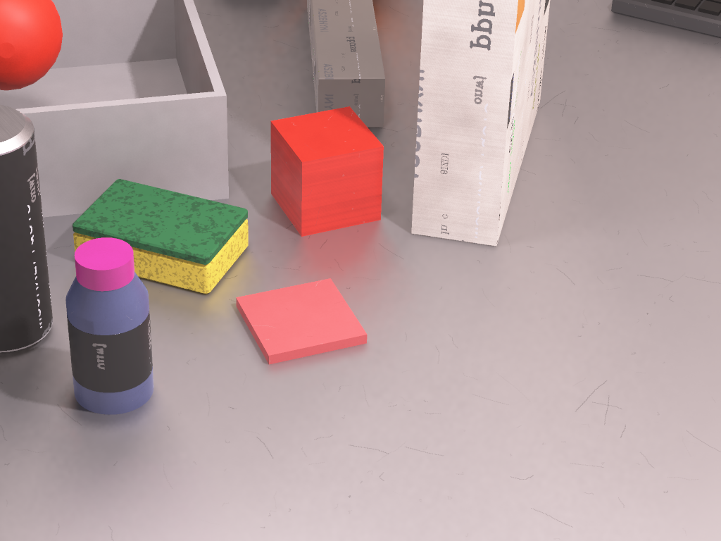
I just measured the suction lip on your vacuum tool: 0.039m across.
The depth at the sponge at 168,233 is 0.98m.
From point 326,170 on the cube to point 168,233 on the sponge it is 0.11m.
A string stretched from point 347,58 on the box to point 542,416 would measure 0.36m.
